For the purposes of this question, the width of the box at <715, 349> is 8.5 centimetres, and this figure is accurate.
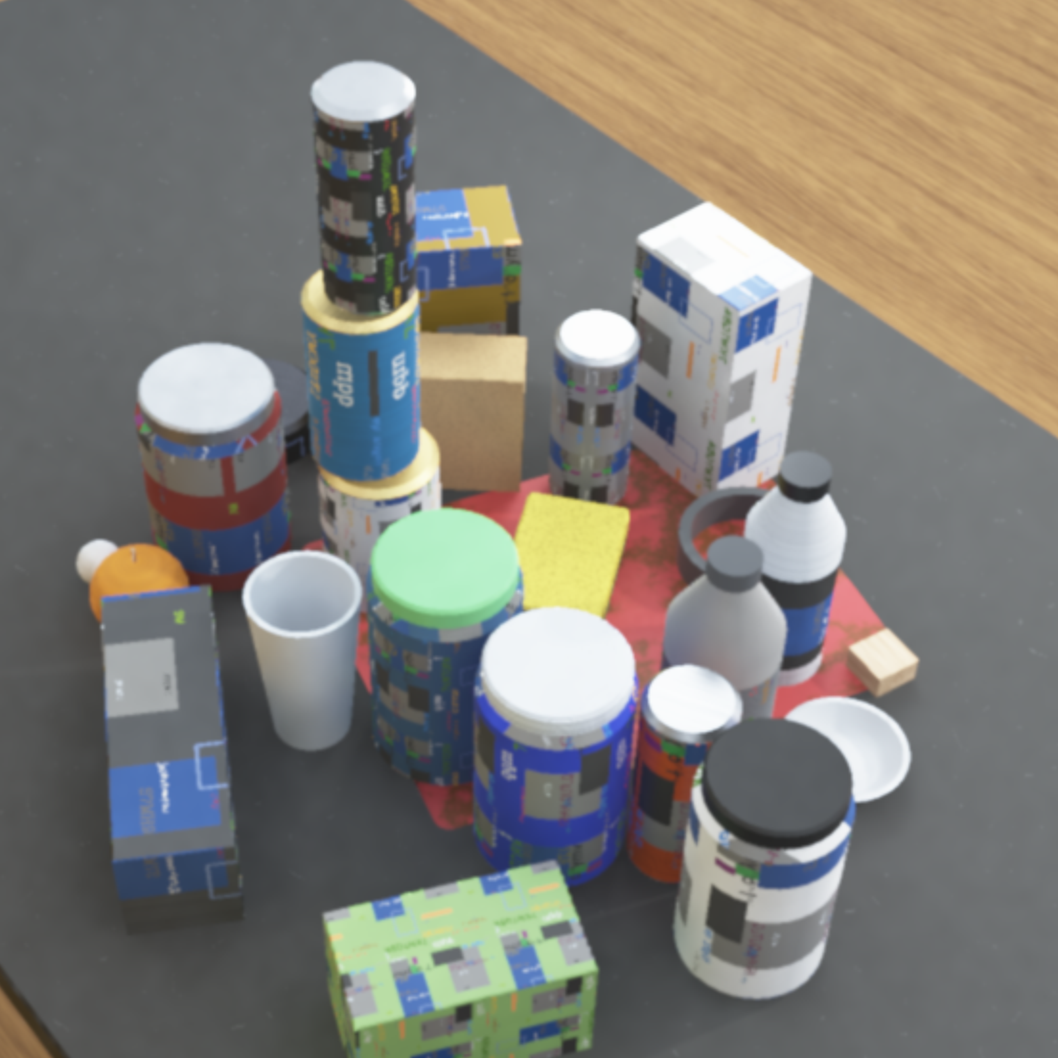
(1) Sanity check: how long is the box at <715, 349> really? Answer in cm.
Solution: 14.9 cm
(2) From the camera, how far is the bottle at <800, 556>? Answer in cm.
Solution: 93.8 cm
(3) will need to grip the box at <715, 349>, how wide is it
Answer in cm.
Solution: 8.5 cm
